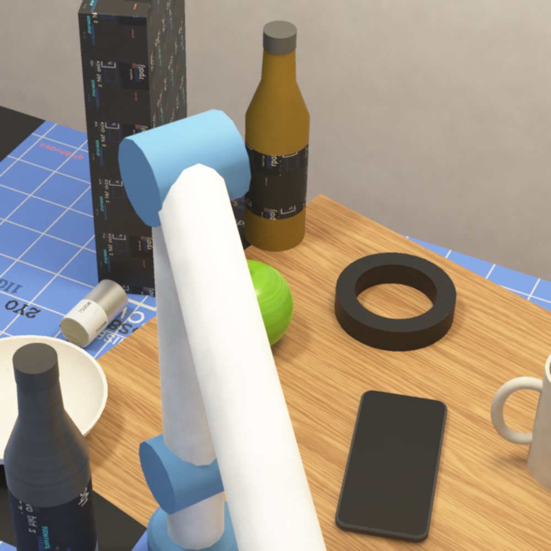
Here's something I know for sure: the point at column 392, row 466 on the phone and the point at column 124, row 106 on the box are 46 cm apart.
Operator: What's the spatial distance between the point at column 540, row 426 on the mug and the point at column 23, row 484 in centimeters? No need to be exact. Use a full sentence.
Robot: A straight line from the point at column 540, row 426 on the mug to the point at column 23, row 484 would be 51 cm long.
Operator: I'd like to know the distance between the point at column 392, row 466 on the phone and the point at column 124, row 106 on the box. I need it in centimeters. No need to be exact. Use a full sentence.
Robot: Measured point to point, the point at column 392, row 466 on the phone and the point at column 124, row 106 on the box are 46 cm apart.
